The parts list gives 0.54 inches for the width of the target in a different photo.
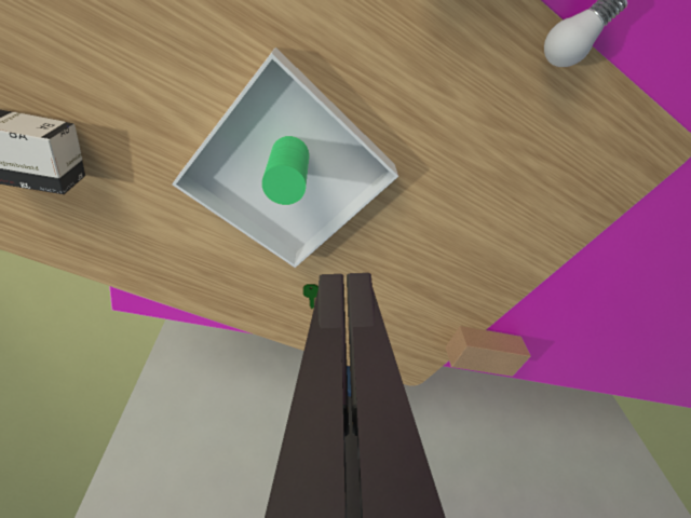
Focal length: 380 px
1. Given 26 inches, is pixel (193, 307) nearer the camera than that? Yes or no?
yes
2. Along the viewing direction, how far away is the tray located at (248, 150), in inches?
around 13 inches
